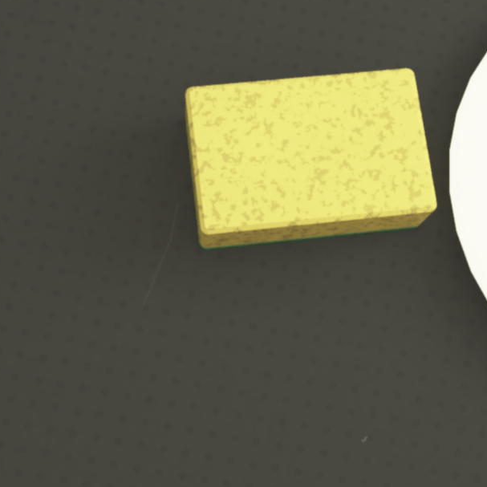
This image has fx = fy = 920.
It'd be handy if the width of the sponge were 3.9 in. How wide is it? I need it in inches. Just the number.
3
